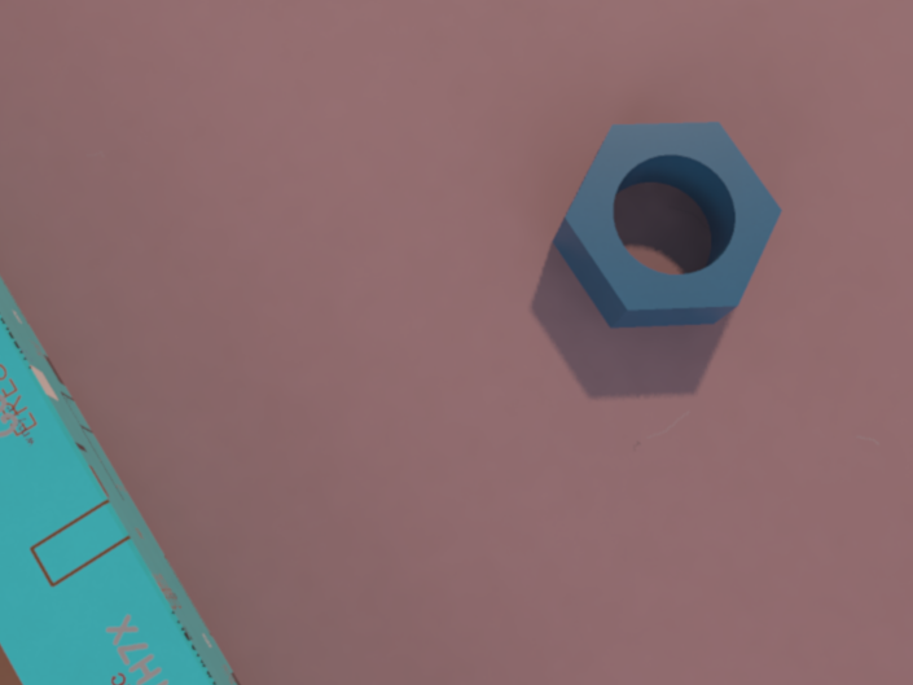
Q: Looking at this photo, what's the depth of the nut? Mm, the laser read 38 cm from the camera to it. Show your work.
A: Depth ≈ 38.0 cm (given)
There's nothing to calculate: the depth is 38.0 cm.
